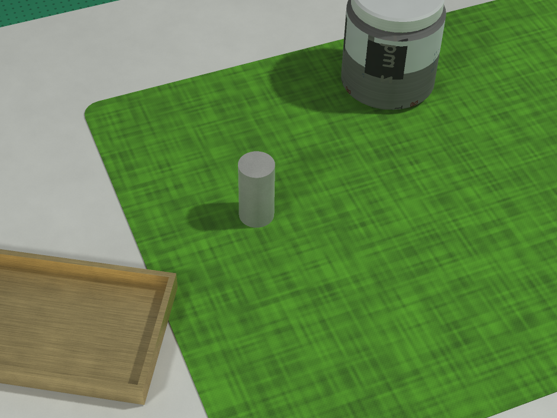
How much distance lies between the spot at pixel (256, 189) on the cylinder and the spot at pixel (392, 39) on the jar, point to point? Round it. 7 in.
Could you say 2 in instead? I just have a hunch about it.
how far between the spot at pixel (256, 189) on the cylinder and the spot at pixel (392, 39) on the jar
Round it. 7 in.
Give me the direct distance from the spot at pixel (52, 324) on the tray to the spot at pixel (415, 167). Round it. 13 in.
